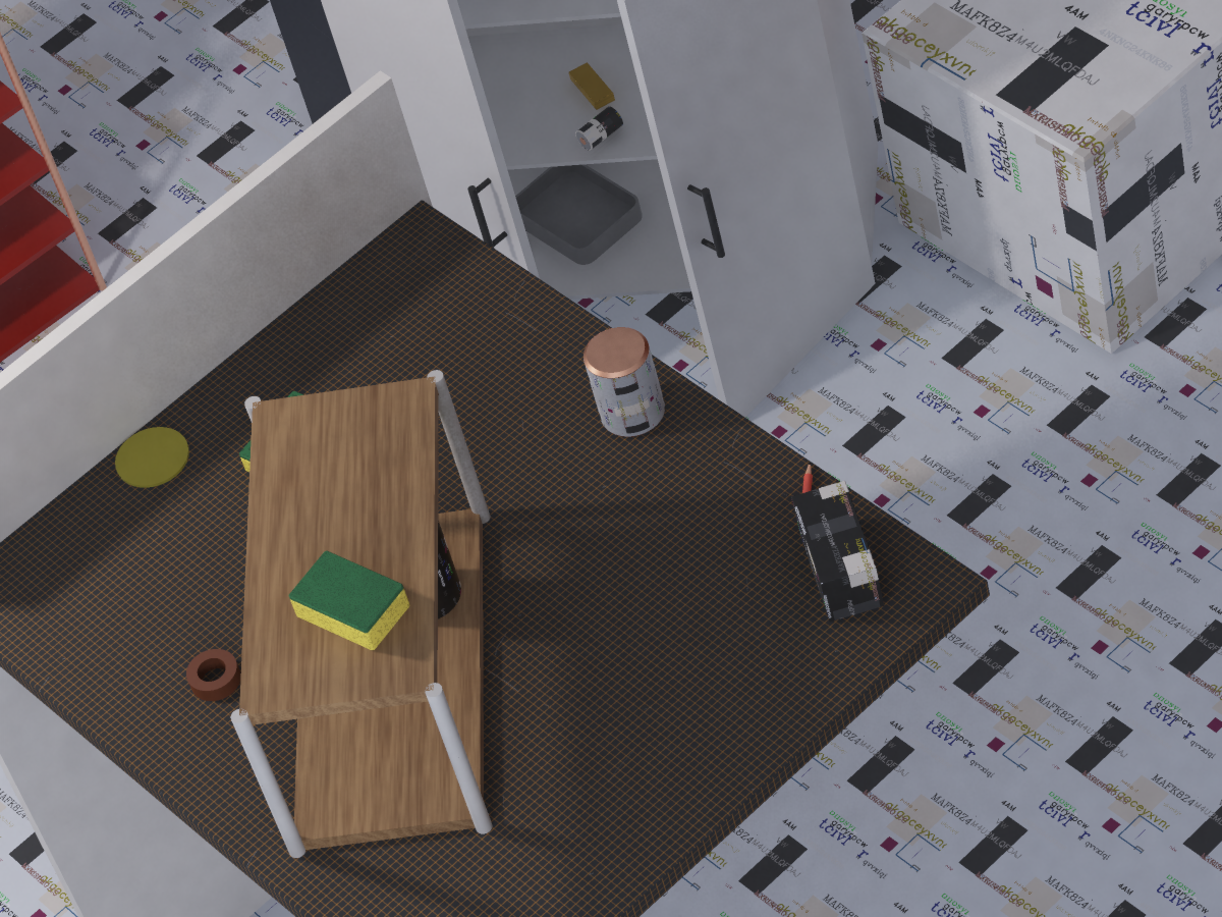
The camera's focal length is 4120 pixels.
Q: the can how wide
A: 0.07 m
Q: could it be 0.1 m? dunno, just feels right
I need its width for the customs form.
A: 0.07 m, roughly.
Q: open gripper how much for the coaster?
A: It measures about 0.09 m.
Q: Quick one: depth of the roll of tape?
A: That's 4.49 m.
